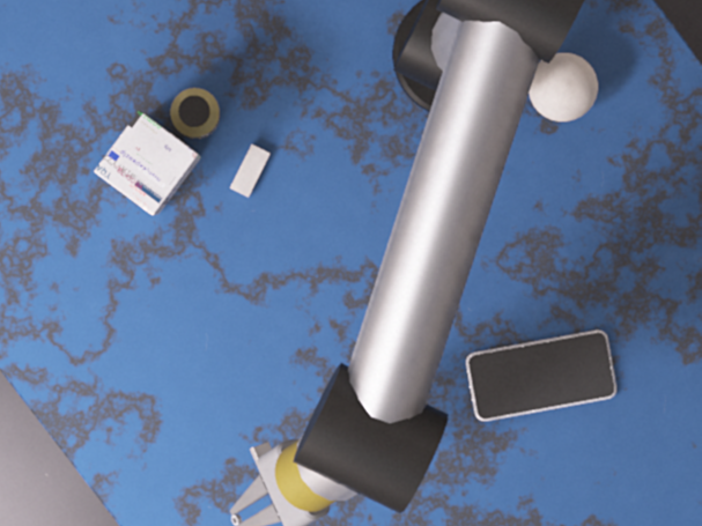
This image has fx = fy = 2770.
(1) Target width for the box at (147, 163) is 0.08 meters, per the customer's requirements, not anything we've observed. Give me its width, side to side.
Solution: About 0.07 meters
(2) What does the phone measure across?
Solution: About 0.07 meters
